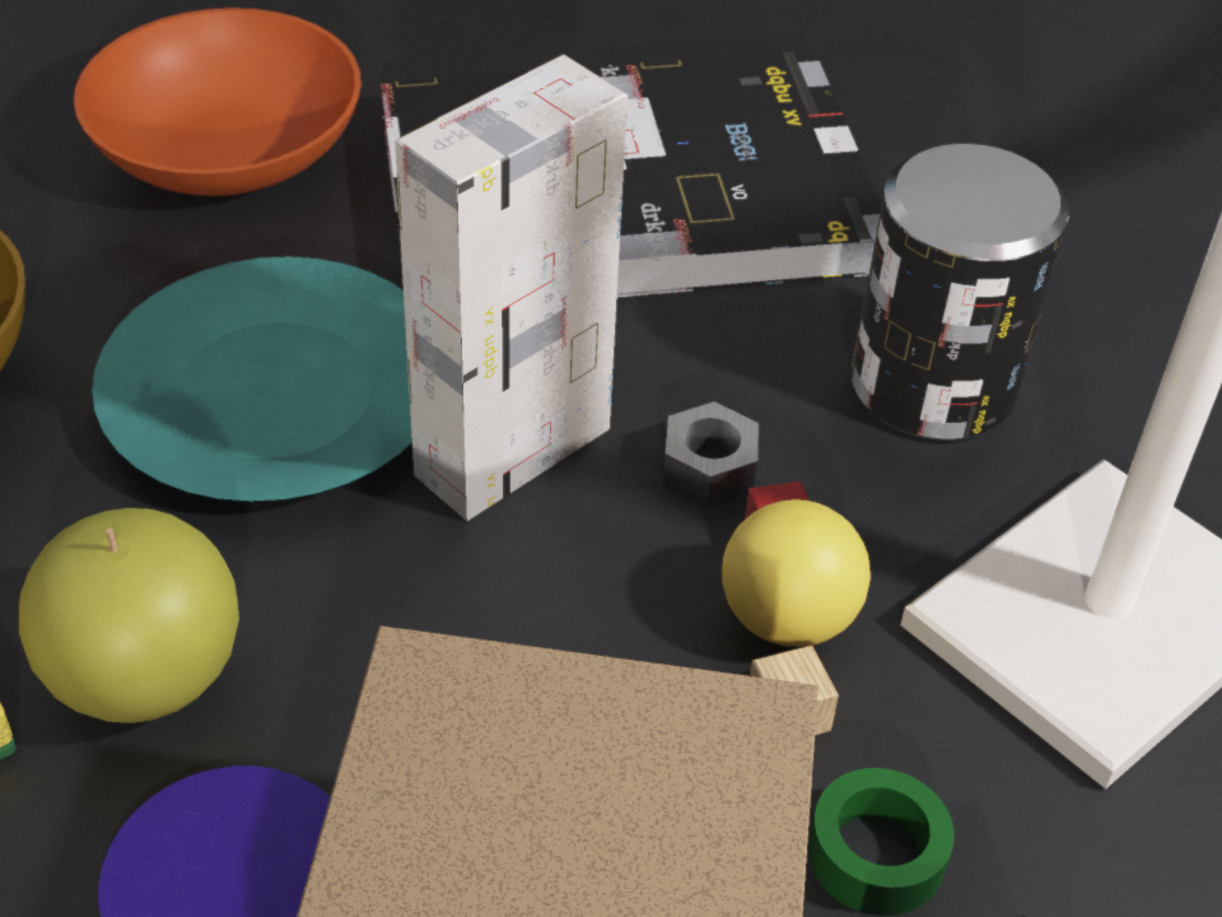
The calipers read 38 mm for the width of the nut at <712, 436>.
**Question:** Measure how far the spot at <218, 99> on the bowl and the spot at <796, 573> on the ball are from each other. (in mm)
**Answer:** 456 mm

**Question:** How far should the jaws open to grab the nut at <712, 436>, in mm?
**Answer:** 38 mm

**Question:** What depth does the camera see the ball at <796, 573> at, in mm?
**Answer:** 676 mm

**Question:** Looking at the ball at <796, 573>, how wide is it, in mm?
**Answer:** 55 mm

